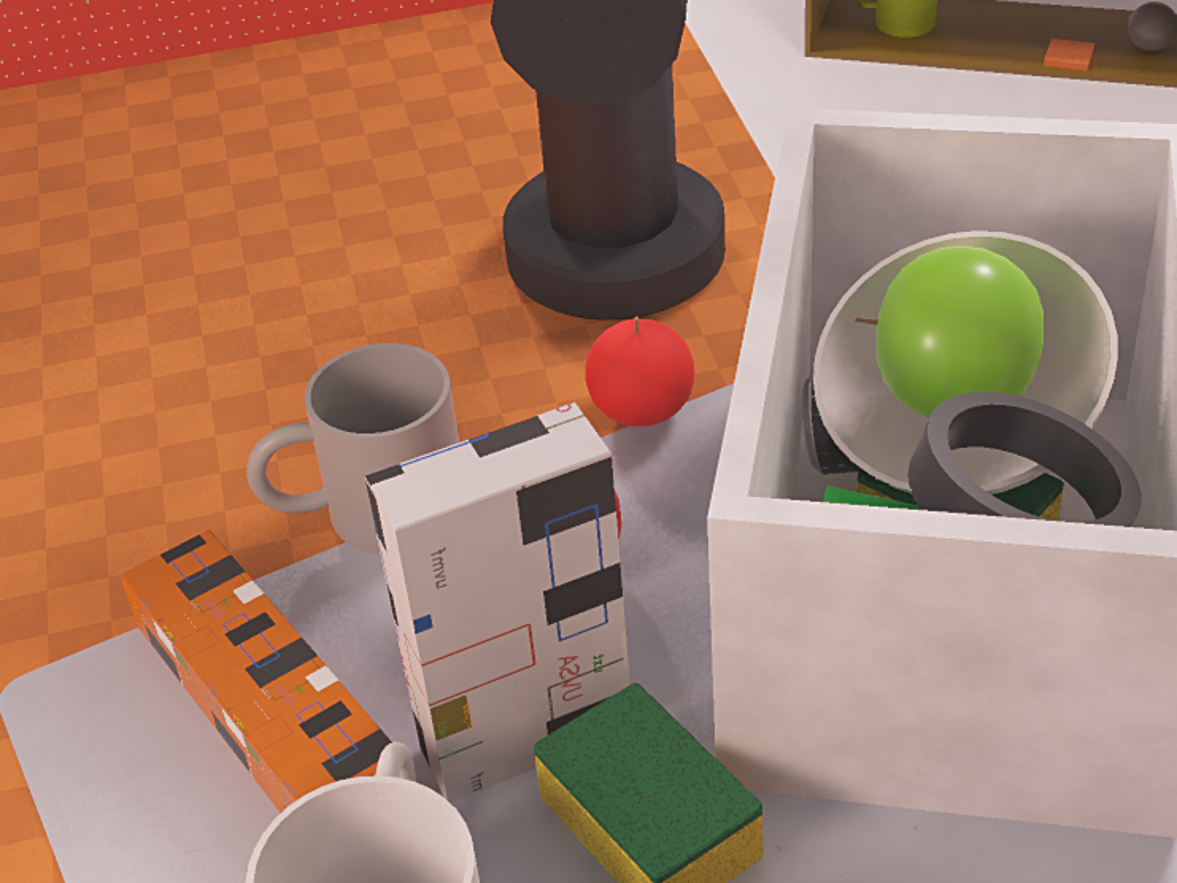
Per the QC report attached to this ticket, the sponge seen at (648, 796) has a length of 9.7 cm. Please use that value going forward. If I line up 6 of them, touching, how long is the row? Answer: Going by the figure you gave, it's 58.2 cm.
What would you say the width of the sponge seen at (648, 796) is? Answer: 6.7 cm
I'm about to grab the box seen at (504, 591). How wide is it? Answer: 9.8 cm wide.
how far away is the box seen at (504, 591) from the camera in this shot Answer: That's 76.1 cm.
